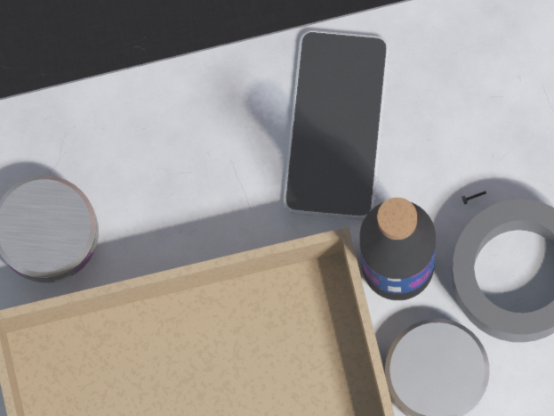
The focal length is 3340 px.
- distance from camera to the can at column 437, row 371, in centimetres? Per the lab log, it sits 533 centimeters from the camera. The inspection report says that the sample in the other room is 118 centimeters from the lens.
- 533 centimeters
